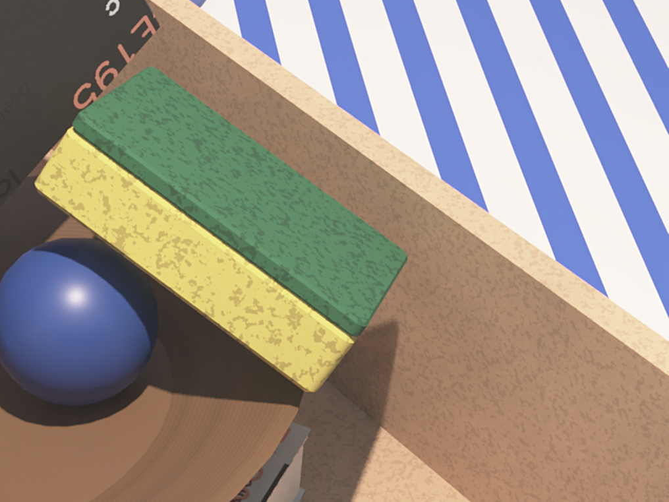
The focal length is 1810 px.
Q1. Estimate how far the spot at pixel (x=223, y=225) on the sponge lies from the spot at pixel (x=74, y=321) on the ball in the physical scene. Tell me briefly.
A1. It comes to 6.2 centimeters.

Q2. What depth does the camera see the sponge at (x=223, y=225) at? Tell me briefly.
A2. It's 55.4 centimeters away.

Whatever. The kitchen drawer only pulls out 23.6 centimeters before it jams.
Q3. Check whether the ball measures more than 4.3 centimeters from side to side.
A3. Yes.

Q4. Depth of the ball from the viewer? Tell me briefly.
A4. 57.9 centimeters from the camera.

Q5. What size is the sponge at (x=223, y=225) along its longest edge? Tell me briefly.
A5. Roughly 10.9 centimeters at its longest.

